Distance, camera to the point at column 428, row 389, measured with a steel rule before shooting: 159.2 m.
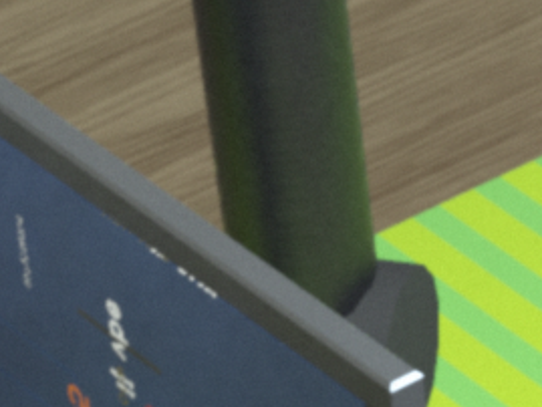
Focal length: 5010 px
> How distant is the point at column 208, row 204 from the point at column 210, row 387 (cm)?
That's roughly 217.1 cm.
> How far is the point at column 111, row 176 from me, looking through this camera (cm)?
Depth: 105.2 cm.
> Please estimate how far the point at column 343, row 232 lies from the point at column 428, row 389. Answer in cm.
approx 8.5 cm
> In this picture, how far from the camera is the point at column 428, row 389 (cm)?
Roughly 159.2 cm. The 159.2 m figure must have the wrong number or unit.
